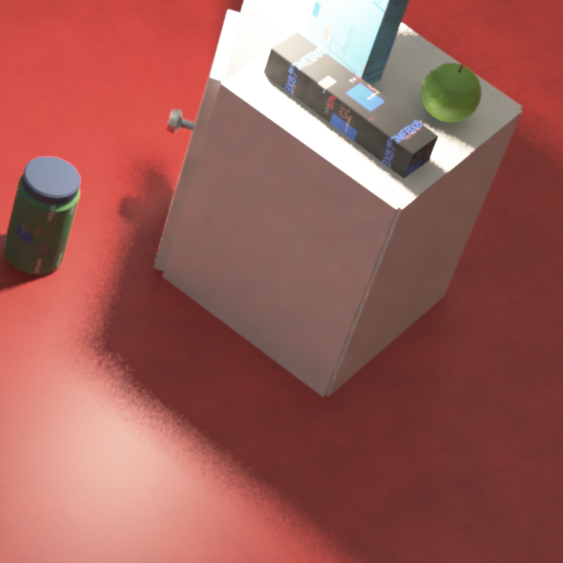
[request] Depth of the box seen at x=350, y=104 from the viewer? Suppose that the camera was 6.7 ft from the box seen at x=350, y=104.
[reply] 6.7 ft
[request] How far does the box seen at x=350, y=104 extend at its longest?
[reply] 0.5 ft
